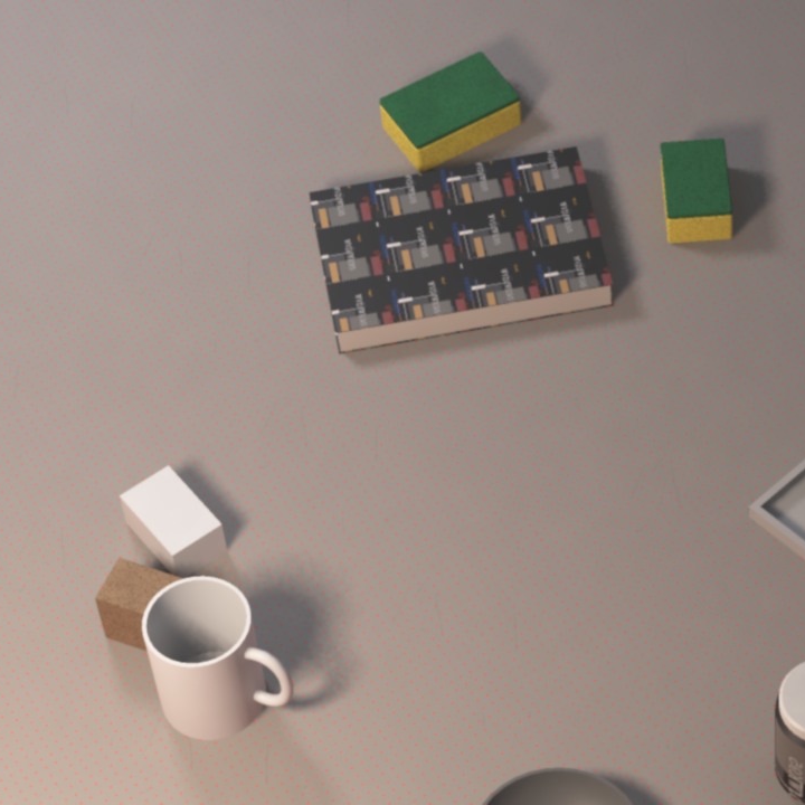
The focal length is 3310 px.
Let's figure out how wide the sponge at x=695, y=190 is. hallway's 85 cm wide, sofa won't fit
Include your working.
Depth ≈ 299.1 cm
Edges: (663, 193), (729, 187)
Span in the image = √((729 − 663)² + (193 − 187)²) = 66 px
Physical span = depth × span in the image ÷ focal length = 299.1 × 66 ÷ 3310 = 6.0 cm
